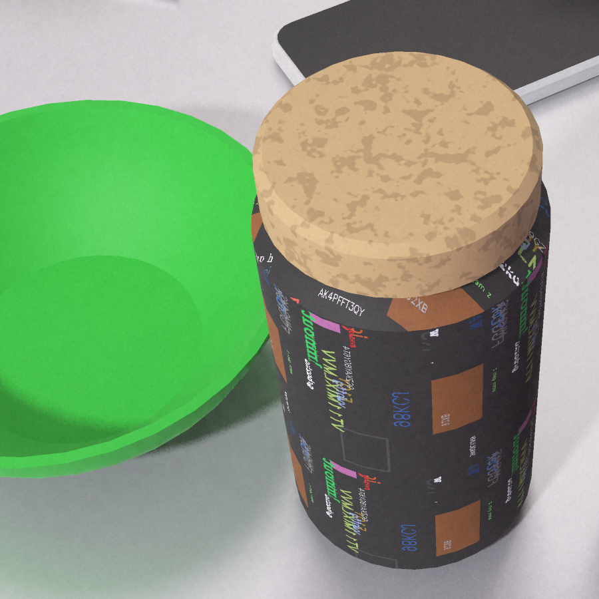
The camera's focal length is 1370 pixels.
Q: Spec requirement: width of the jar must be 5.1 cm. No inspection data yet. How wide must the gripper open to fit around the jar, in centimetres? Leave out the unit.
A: 5.7
